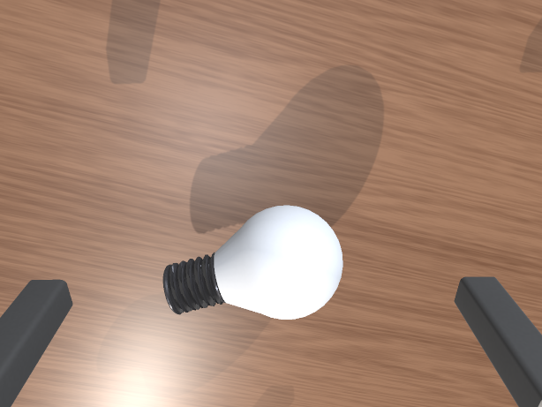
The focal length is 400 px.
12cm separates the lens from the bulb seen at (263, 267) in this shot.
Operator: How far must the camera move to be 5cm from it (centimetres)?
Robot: 7
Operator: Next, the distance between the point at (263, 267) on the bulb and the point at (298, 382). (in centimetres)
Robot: 9.7
